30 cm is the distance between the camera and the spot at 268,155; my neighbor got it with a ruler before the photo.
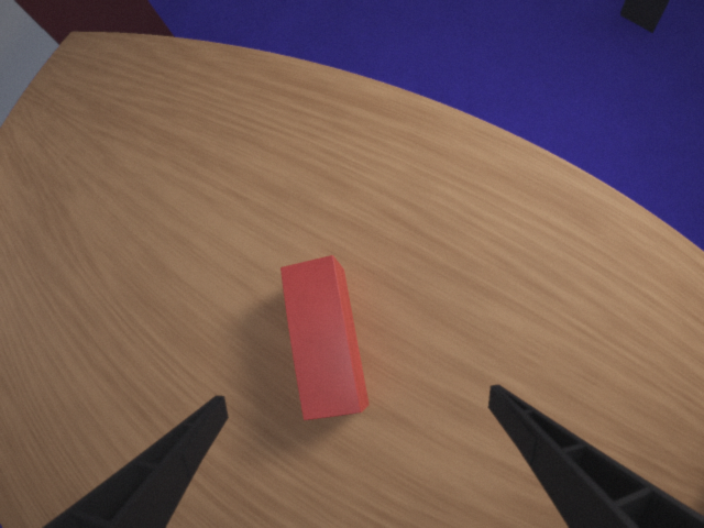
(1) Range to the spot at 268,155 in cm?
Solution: 30
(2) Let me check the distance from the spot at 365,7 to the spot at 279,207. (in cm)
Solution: 173.9
